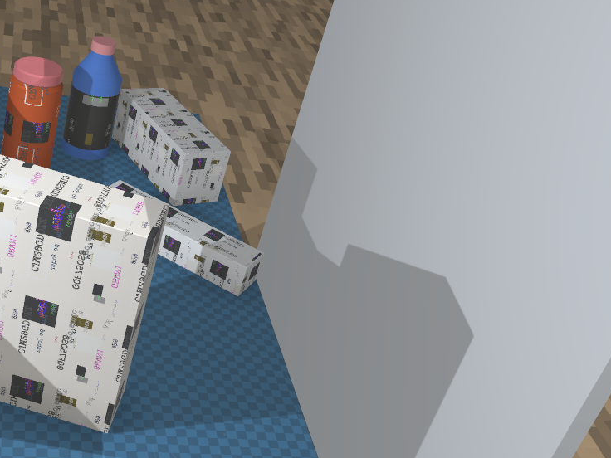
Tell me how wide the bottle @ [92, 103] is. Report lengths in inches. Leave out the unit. 2.4
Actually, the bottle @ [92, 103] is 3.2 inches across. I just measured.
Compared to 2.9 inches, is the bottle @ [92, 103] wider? yes
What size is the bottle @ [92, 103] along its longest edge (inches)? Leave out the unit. 8.6
